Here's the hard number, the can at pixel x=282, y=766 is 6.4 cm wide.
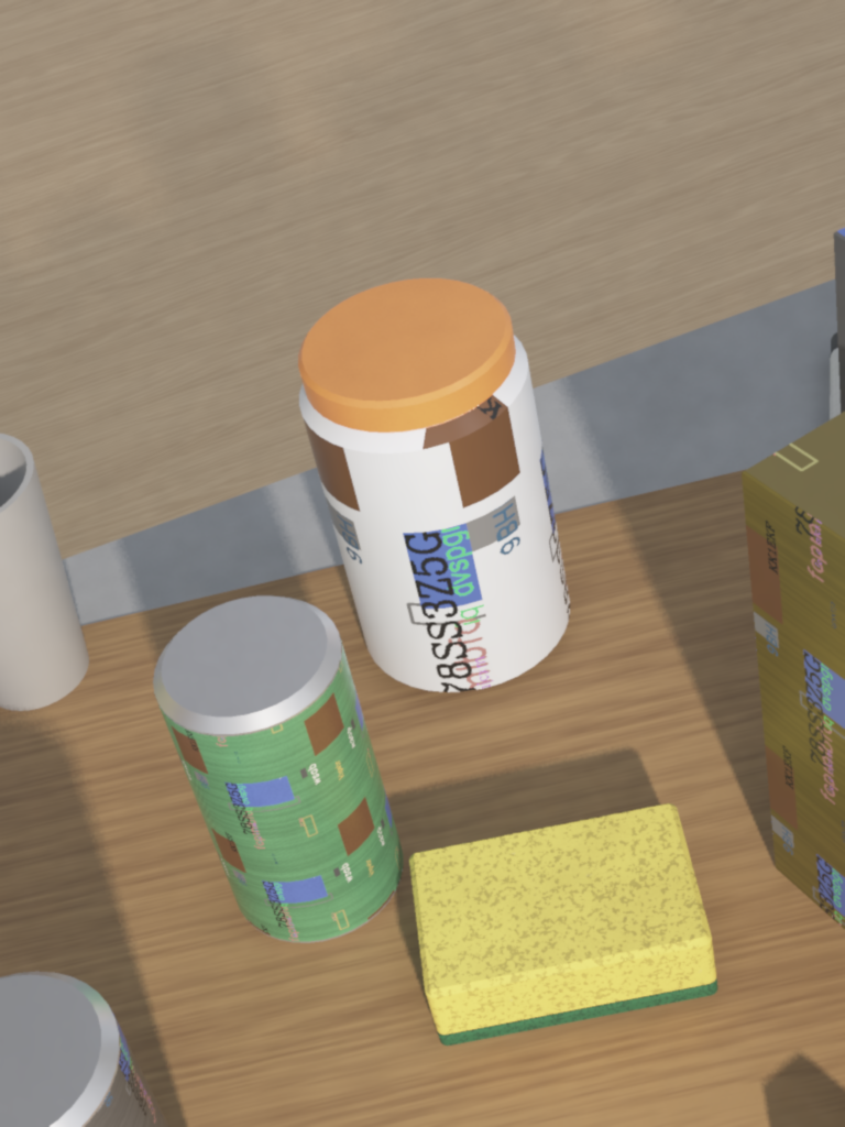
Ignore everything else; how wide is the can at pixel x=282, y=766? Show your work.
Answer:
Actual span ≈ 6.4 cm (as stated)
Answer: 6.4 cm
